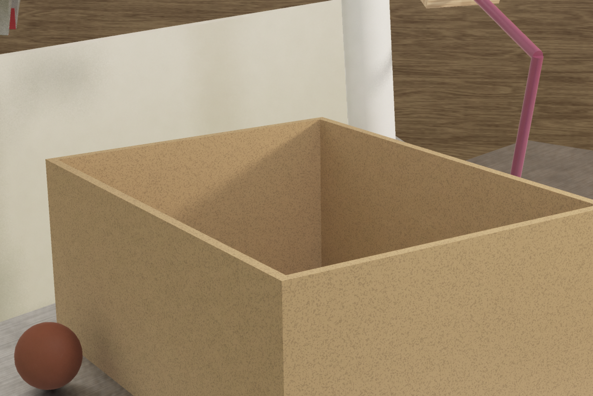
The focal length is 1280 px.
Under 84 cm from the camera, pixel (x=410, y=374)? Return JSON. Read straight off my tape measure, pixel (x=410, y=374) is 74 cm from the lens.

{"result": true}

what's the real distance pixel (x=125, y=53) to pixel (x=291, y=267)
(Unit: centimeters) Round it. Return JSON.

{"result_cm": 44}

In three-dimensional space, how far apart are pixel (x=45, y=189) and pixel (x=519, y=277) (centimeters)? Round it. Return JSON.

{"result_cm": 71}

